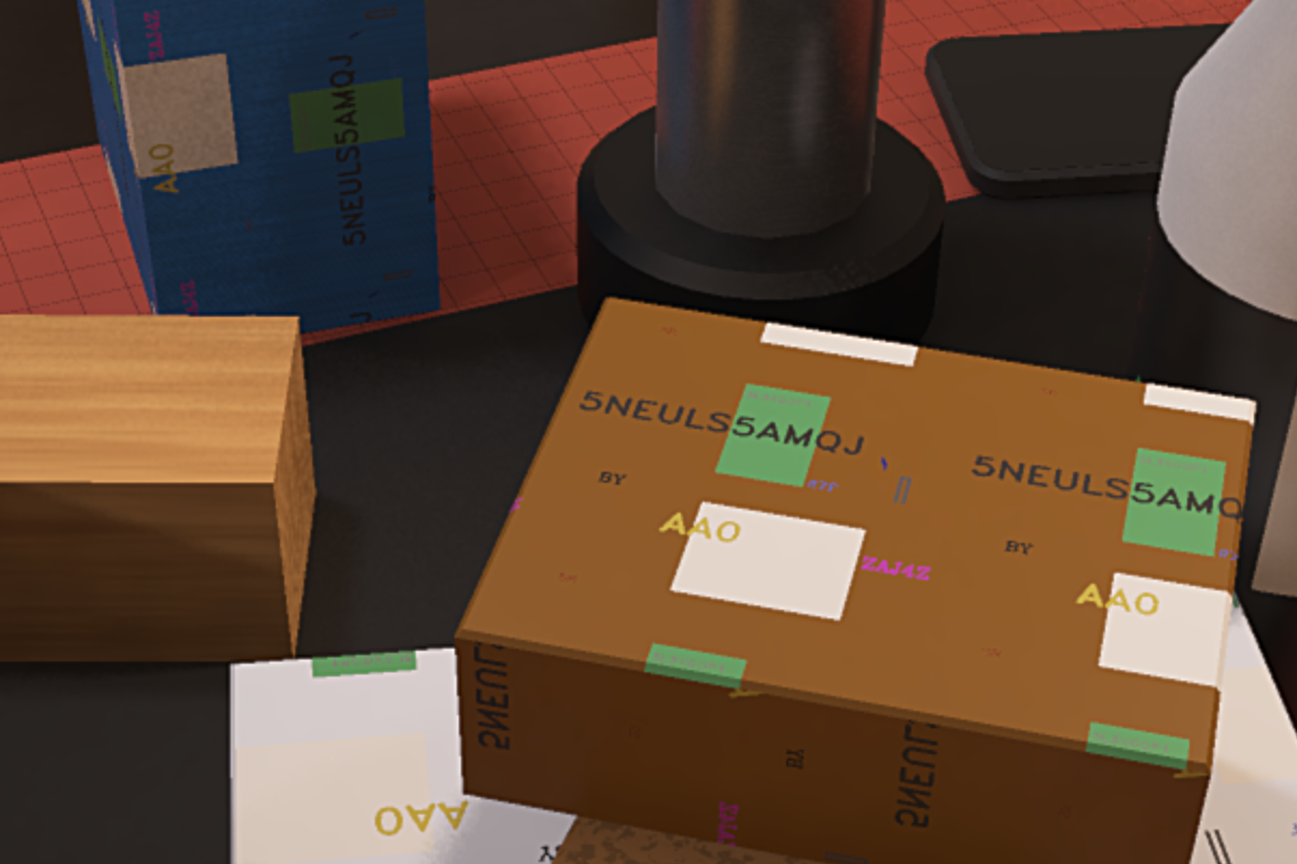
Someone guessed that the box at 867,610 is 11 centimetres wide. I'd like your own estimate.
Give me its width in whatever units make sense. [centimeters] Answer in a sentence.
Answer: The physical width of the box at 867,610 comes out to 8.8 centimetres.
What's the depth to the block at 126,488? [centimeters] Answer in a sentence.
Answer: Seen from the camera, the block at 126,488 lies at a depth of 47.9 centimetres.
